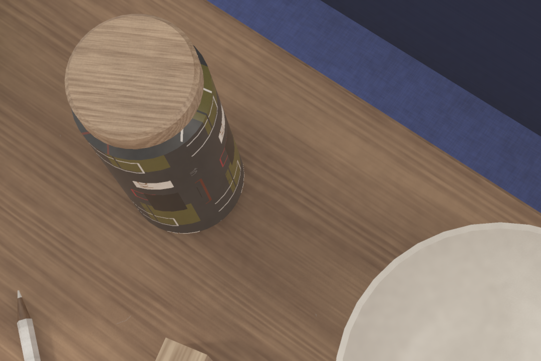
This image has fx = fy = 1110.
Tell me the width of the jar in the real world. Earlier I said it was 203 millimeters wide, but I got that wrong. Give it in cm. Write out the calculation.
Depth ≈ 47.8 cm
Endpoints: (104, 163), (213, 82)
Span in the image = sqrt((213 - 104)^2 + (163 - 82)^2) = 136 px
Physical span = depth * span in the image / focal length = 47.8 * 136 / 1110 = 5.9 cm
